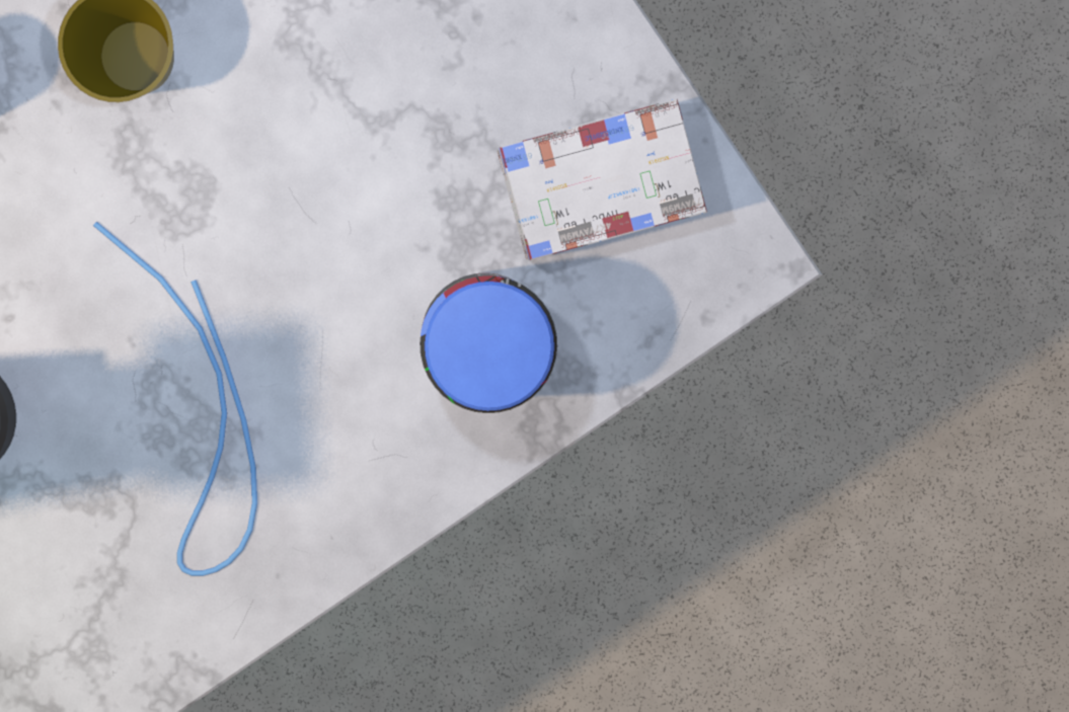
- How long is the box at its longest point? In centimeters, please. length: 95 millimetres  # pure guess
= 11.9
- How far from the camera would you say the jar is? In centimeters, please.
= 119.6
